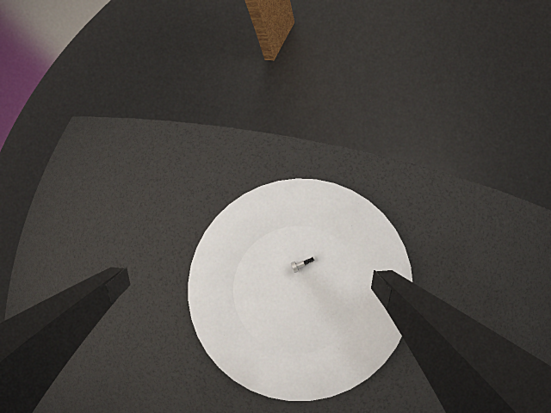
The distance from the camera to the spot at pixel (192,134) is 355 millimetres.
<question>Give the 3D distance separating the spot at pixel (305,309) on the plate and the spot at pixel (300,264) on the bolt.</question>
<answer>It comes to 47 millimetres.</answer>
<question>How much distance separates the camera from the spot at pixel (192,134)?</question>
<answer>That's given as 355 millimetres.</answer>
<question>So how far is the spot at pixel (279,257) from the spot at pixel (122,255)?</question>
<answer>It comes to 226 millimetres.</answer>
